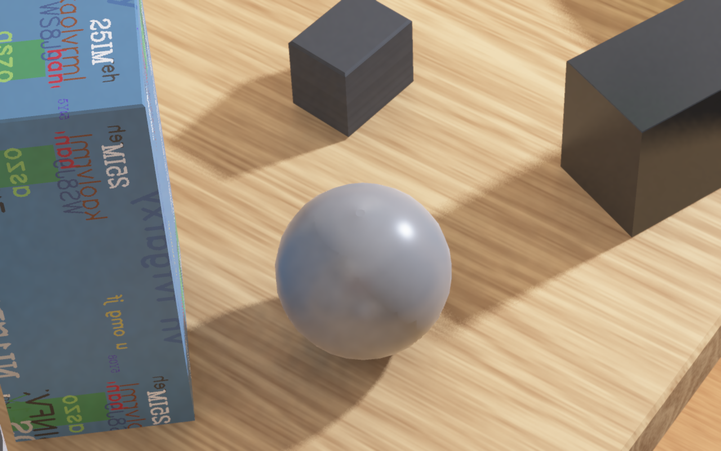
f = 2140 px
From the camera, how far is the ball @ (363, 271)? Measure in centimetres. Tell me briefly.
Around 77.3 centimetres.

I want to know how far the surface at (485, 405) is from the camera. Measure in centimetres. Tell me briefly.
That's 80.5 centimetres.

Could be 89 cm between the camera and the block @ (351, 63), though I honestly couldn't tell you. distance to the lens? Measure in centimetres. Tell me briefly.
Roughly 87.2 centimetres from the viewpoint.

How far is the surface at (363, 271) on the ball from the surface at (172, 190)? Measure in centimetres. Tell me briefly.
Close to 13.7 centimetres.

